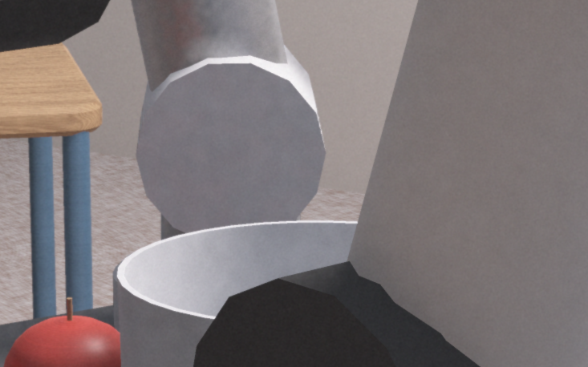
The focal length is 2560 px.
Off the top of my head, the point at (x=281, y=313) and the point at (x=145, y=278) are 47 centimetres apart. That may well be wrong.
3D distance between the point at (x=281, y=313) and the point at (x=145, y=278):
43.6 centimetres
